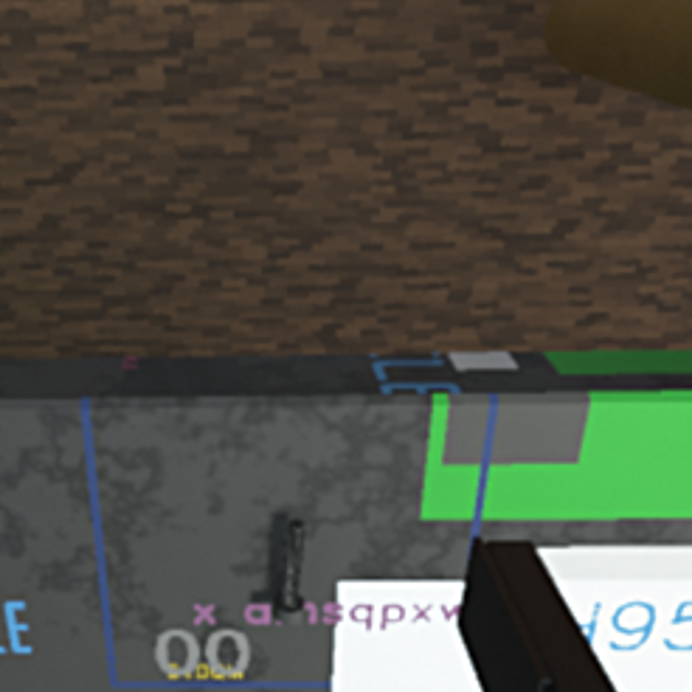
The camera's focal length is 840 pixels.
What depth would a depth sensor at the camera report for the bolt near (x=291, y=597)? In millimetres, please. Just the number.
239
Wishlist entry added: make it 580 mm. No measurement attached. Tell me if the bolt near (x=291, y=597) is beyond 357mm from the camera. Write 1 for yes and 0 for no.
0
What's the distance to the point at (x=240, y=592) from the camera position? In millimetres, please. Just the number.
245
